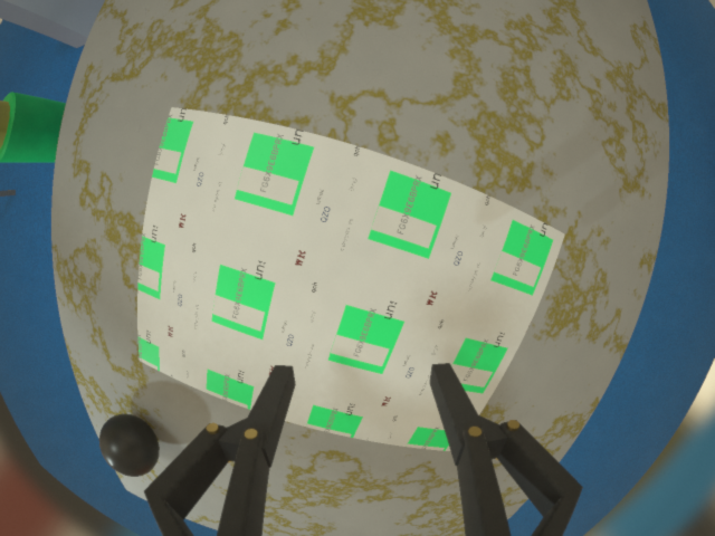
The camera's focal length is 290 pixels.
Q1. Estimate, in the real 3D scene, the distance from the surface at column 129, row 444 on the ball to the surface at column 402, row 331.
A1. Roughly 26.4 cm

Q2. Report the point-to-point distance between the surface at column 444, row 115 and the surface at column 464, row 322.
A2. Roughly 13.7 cm

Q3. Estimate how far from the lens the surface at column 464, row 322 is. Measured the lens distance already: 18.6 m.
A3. I think there's been a mix-up: it looks like 18.6 cm, not 18.6 m.

